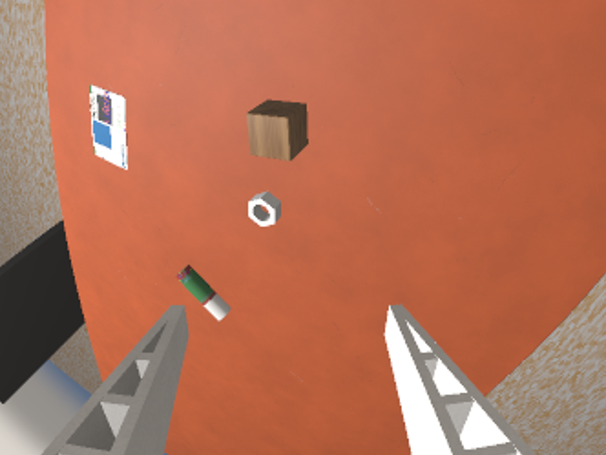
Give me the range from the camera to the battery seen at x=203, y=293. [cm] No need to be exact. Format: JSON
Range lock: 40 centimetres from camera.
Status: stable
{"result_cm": 40}
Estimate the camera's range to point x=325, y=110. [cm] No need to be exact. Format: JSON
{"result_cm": 26}
